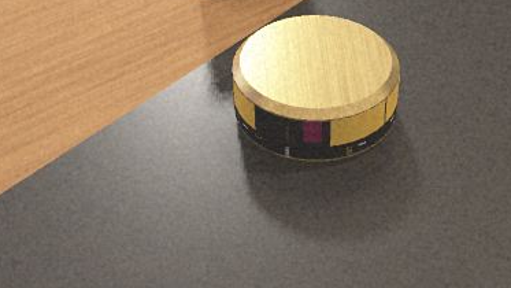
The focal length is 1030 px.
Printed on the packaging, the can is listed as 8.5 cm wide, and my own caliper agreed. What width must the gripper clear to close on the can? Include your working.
Real size = 8.5 cm (your figure)
So the width is 8.5 cm.
